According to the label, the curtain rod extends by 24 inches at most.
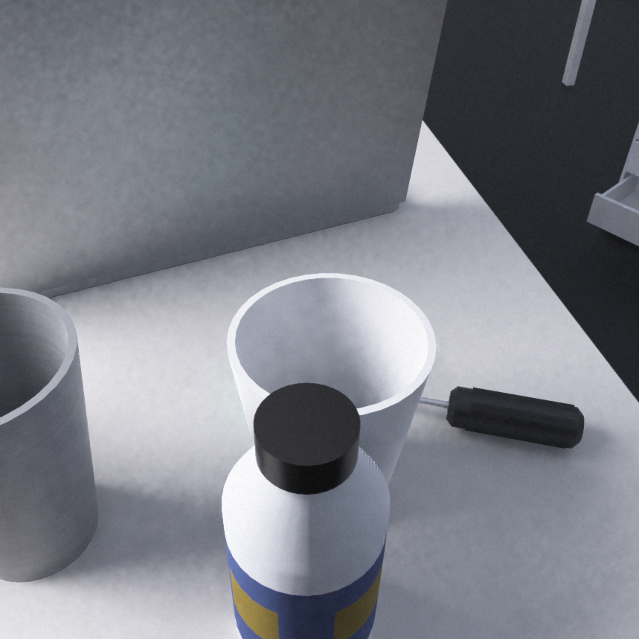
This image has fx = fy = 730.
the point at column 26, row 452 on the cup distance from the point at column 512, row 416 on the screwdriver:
8.3 inches
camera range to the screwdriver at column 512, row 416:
13.2 inches
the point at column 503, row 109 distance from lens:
99.2 inches
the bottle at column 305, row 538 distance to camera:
8.1 inches
